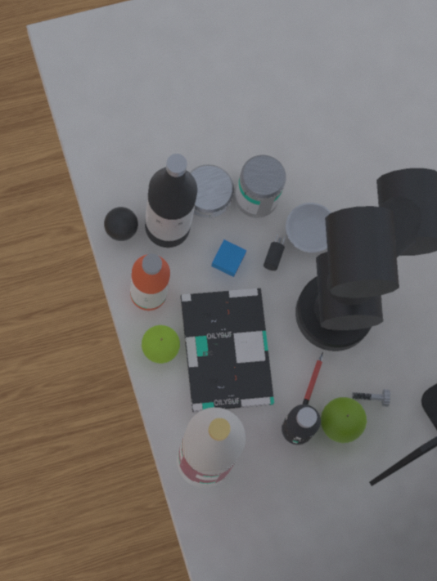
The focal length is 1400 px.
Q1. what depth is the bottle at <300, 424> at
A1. 2.16m

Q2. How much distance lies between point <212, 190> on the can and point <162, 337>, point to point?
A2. 0.27m

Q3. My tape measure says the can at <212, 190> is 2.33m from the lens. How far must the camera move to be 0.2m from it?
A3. 2.13m

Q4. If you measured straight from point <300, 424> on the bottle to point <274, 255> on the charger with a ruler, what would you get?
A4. 0.31m

